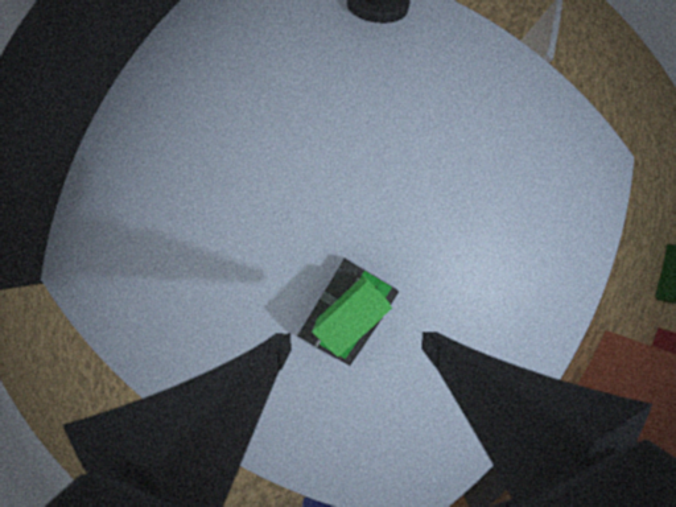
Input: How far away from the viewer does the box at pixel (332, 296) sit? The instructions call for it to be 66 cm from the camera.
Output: Approximately 26.5 cm
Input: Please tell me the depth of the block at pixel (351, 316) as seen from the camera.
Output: Approximately 22.1 cm
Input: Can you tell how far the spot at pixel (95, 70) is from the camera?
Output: Approximately 23.6 cm
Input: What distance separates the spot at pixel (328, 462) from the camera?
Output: Approximately 29.4 cm
